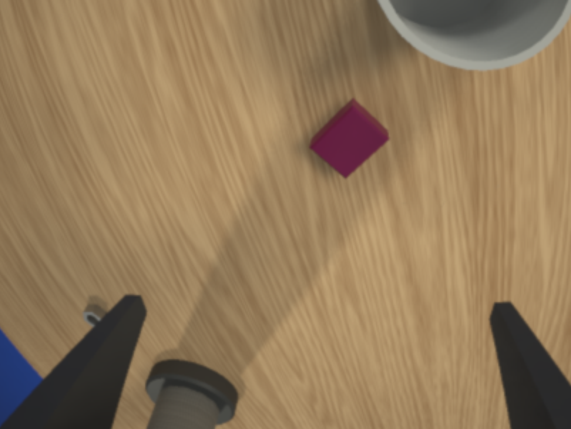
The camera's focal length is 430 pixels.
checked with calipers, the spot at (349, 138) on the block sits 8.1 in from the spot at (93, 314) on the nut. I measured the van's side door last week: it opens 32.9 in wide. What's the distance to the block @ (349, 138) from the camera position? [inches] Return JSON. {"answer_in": 6.4}
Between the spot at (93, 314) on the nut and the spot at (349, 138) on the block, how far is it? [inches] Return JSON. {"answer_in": 8.1}
